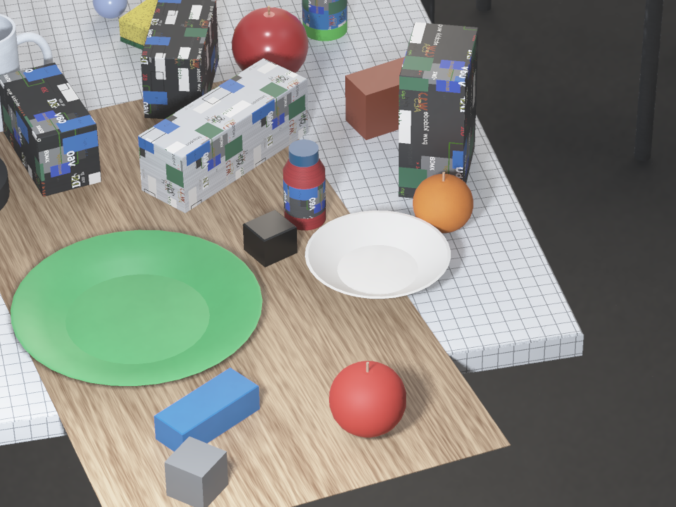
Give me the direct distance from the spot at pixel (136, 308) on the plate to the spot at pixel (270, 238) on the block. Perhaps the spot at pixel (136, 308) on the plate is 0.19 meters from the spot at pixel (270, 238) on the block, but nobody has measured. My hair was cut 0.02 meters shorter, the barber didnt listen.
0.15 meters

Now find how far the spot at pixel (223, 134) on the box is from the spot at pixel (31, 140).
0.2 meters

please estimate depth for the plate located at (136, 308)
2.4 meters

